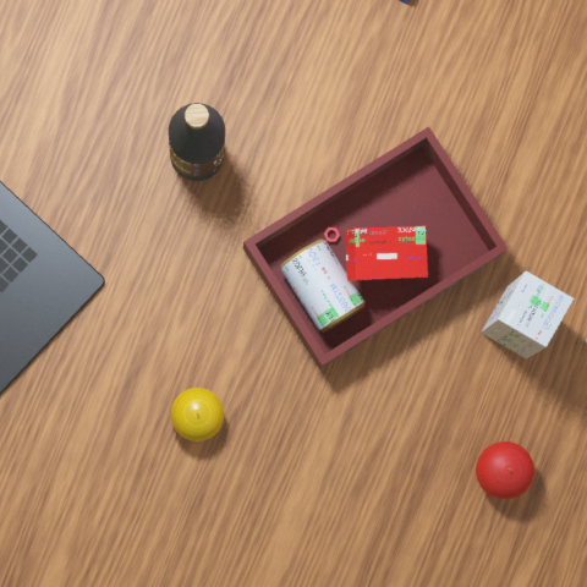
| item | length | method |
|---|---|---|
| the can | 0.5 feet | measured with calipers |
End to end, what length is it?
0.5 feet
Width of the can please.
0.3 feet
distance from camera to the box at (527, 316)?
14 feet
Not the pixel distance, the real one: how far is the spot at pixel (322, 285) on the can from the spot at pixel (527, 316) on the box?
1.3 feet
